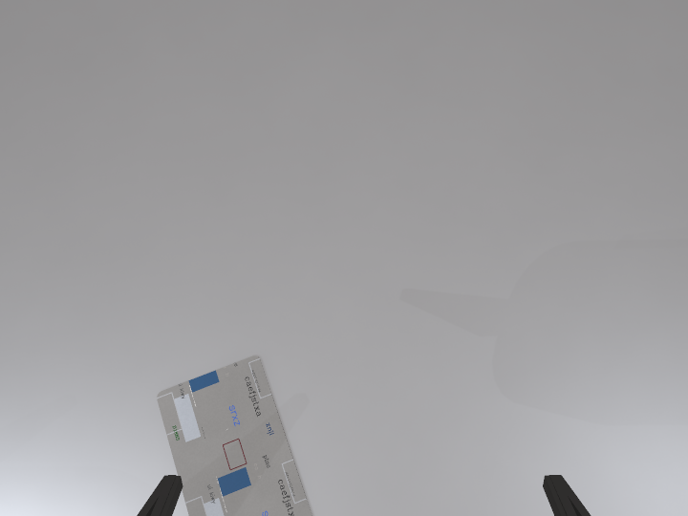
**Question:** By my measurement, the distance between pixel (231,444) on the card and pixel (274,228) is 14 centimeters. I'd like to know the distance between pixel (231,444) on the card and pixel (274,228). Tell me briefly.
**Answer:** Based on your figure, 14 centimeters.

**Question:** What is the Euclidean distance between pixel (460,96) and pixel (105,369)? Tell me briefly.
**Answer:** 30.5 centimeters

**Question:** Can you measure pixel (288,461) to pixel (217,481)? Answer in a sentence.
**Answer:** It comes to 4.3 centimeters.

